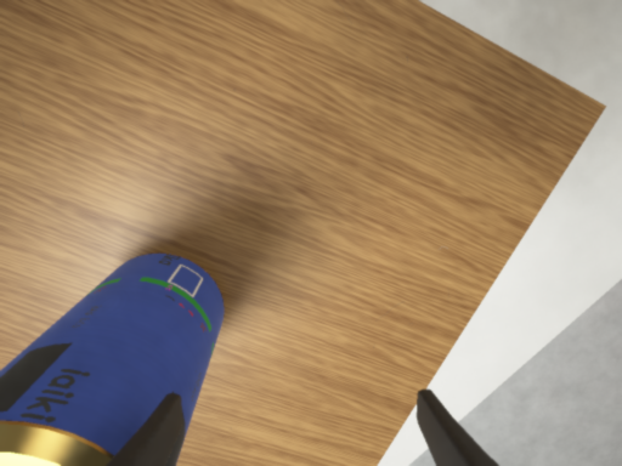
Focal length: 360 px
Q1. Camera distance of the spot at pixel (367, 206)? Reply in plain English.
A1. Somewhere near 7.8 inches.

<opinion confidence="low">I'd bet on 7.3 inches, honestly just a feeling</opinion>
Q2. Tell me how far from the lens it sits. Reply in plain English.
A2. It's 7.8 inches away.

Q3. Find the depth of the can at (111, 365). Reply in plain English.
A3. Depth: 4.4 inches.

